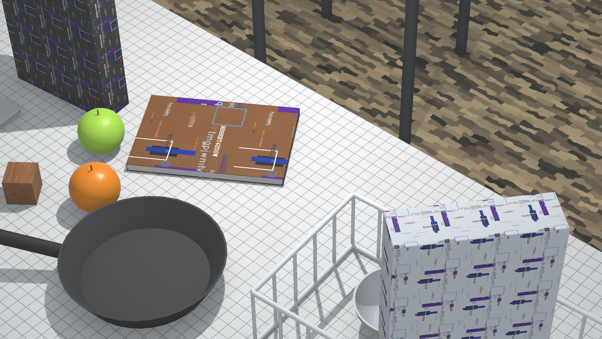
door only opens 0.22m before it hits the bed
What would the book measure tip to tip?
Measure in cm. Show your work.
Depth ≈ 202.6 cm
Edge pixels: (137, 132), (291, 147)
Span in the image = sqrt((291 - 137)^2 + (147 - 132)^2) = 155 px
Focal length ≈ 1280 px
Physical span = depth * span in the image / focal length = 202.6 * 155 / 1280 = 24.5 cm
